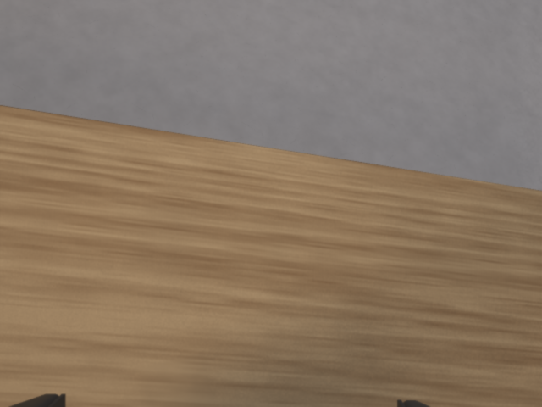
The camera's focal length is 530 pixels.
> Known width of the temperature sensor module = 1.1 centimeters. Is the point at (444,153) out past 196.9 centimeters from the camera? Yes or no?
no
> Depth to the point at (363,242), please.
37 centimeters
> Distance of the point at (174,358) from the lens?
30.3 centimeters
